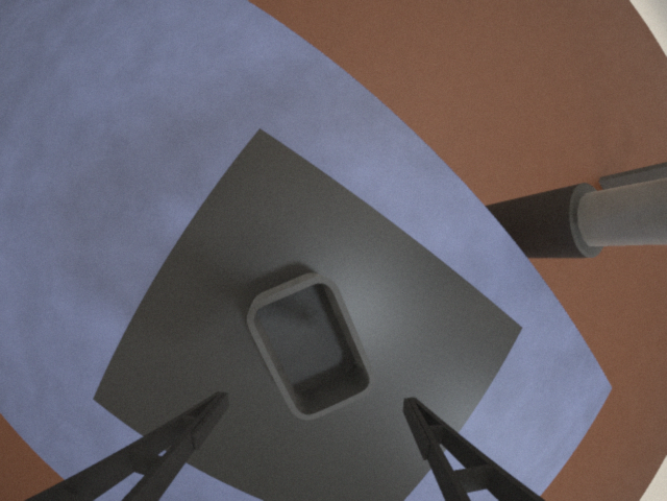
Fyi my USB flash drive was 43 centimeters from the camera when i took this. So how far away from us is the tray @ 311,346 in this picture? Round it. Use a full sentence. The distance from the camera to the tray @ 311,346 is 25 centimeters.
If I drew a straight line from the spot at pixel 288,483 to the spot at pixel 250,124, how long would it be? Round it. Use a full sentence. The spot at pixel 288,483 and the spot at pixel 250,124 are 32 centimeters apart.
